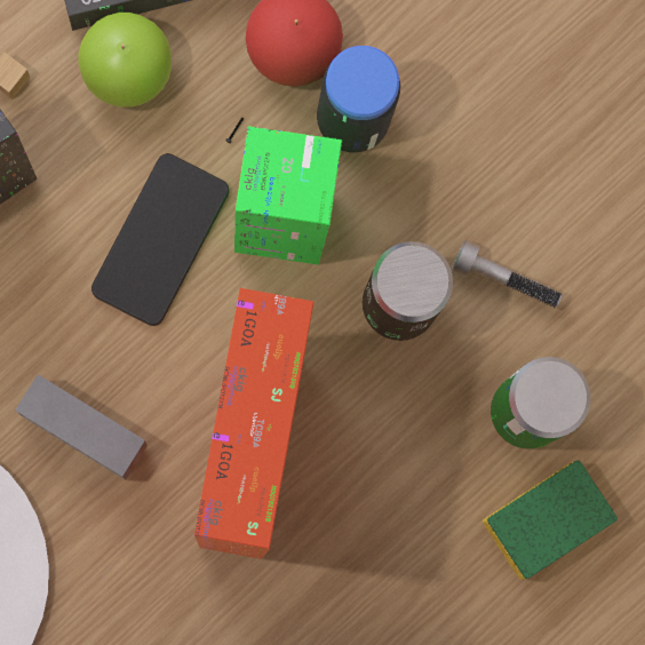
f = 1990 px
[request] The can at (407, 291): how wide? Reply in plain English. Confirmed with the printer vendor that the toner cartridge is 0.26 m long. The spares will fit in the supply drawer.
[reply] About 0.06 m.
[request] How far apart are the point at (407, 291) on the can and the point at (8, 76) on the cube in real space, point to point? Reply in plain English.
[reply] About 0.4 m, straight-line.
